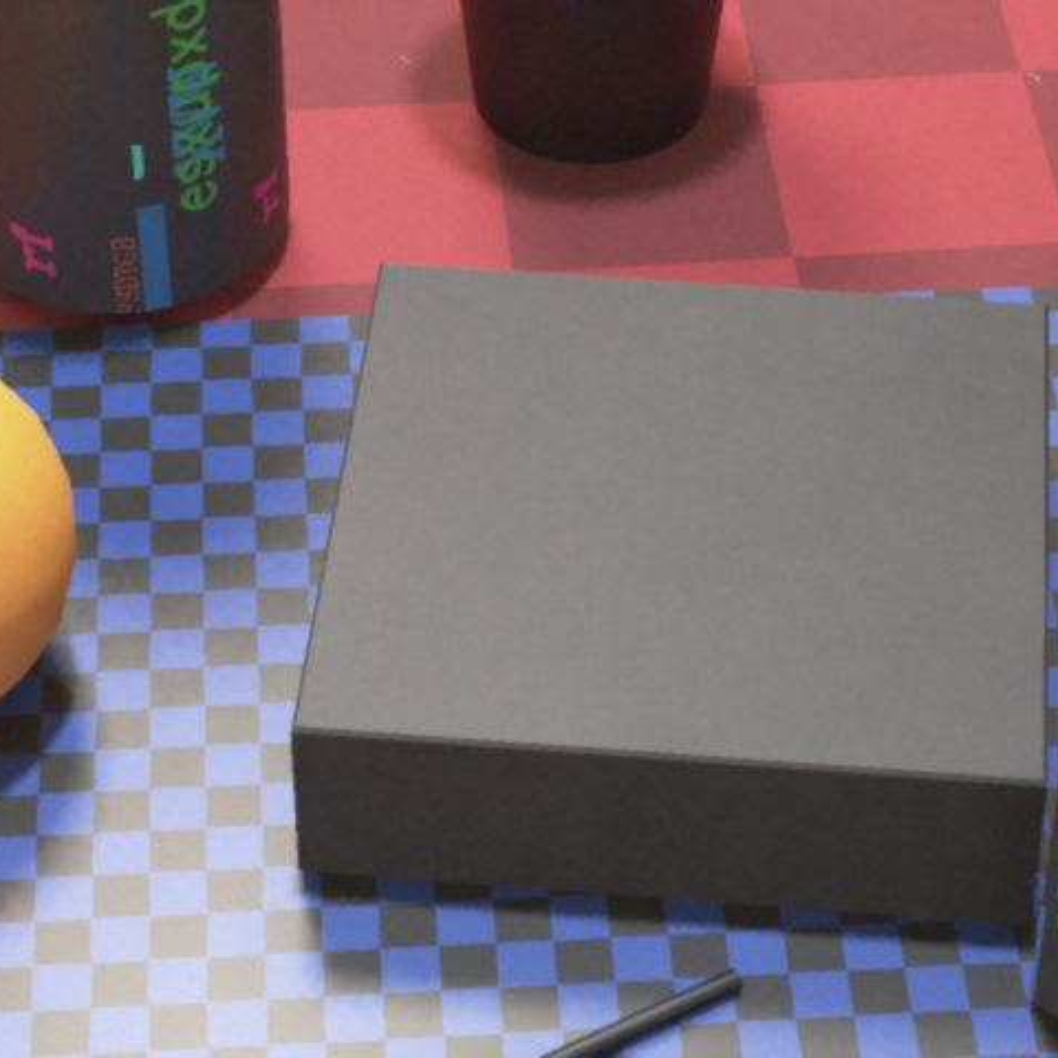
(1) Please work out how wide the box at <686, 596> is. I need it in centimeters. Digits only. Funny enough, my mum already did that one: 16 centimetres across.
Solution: 16
